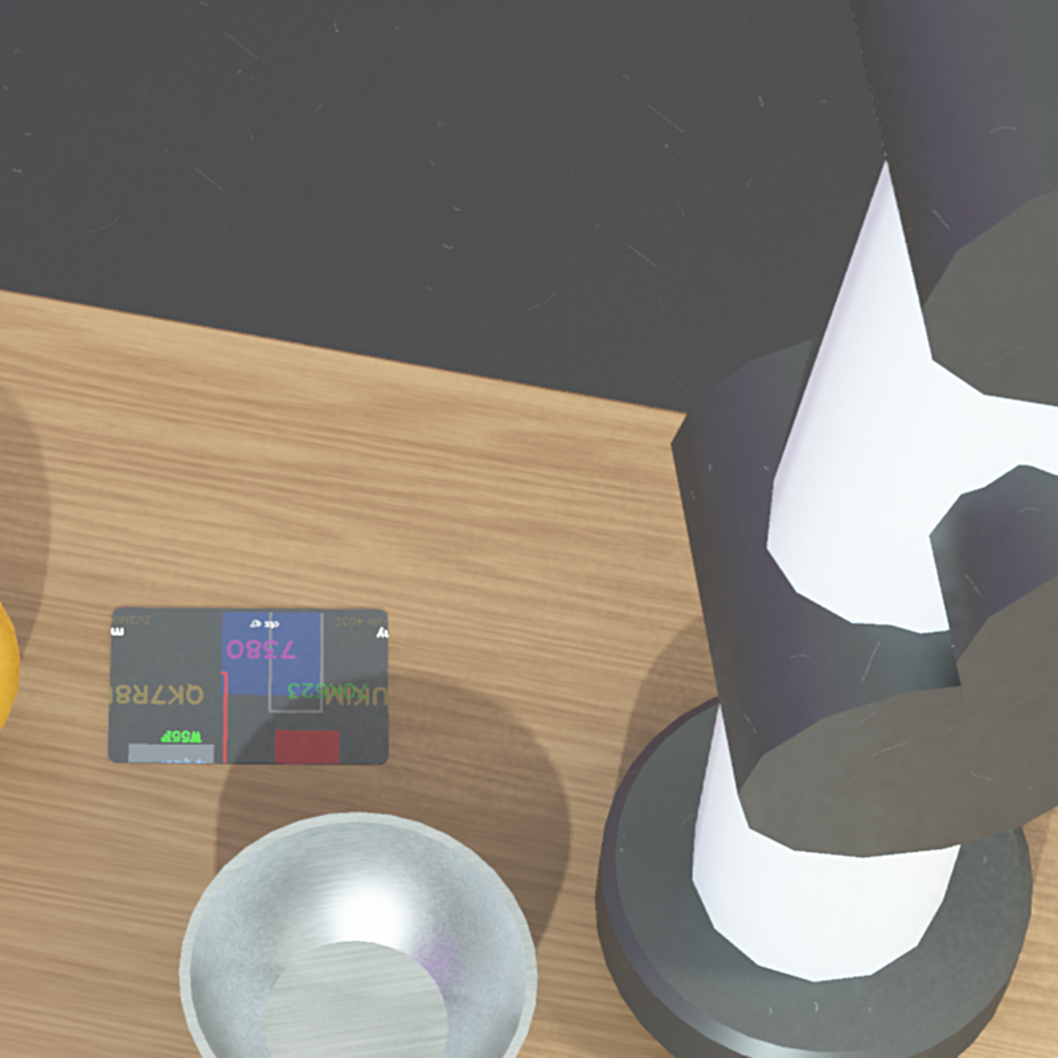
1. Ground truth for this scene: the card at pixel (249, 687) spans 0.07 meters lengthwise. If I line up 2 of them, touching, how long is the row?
0.14 meters
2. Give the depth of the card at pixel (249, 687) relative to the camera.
1.08 meters
